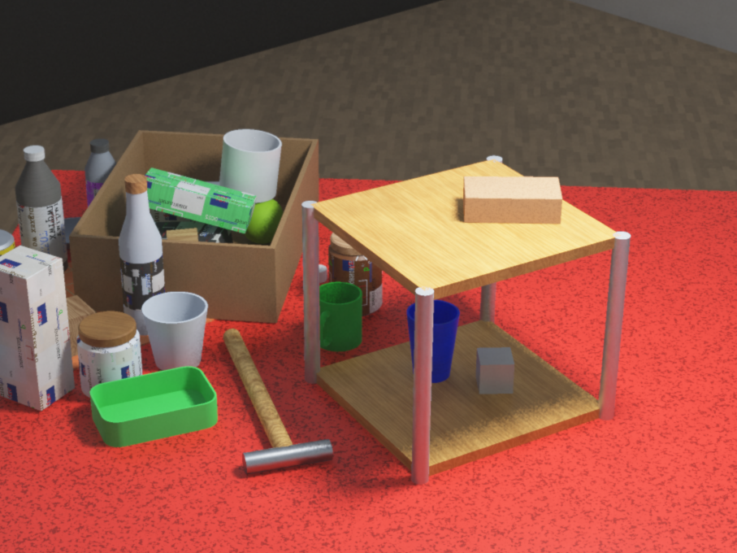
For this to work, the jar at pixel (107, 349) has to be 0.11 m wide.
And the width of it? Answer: Approx. 0.08 m
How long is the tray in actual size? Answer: Approx. 0.16 m
